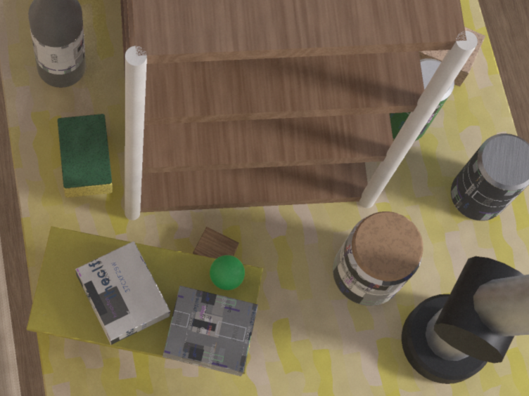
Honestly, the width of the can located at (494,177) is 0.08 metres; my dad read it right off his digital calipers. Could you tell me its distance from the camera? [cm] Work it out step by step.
Actual span = 8.0 cm, as given
Edge pixels: (472, 155), (515, 198)
Span in pixels = sqrt((515 - 472)^2 + (198 - 155)^2) = 61 px
Focal length ≈ 1200 px
Depth = focal length * actual span / span in pixels = 1200 * 8.0 / 61 = 157.4 cm
